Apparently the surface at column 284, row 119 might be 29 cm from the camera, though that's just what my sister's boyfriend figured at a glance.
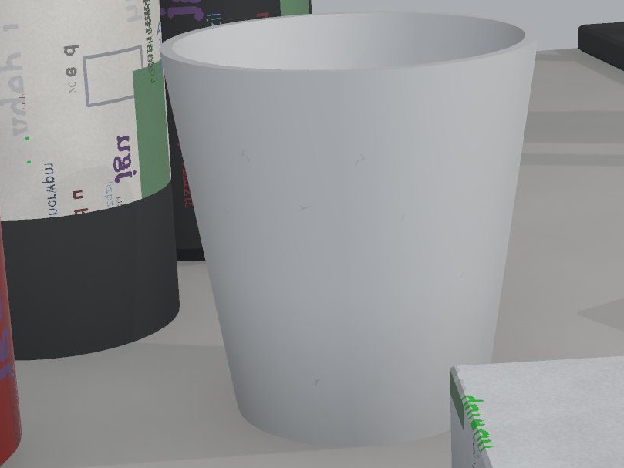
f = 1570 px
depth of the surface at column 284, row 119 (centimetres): 33.4
